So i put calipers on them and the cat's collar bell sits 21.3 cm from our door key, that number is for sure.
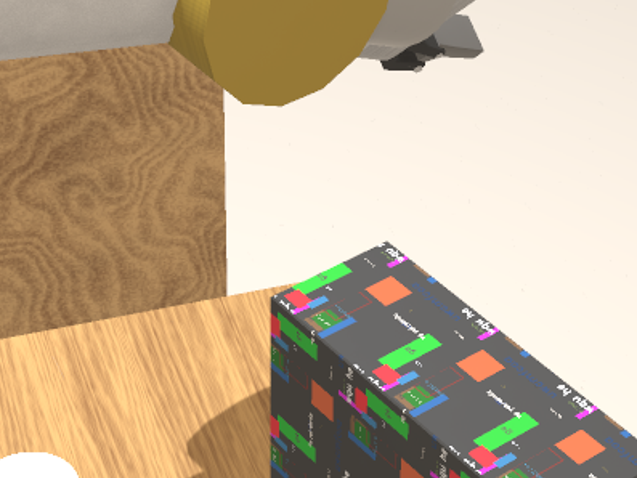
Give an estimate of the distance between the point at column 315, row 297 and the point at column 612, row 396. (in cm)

Roughly 126.7 cm.

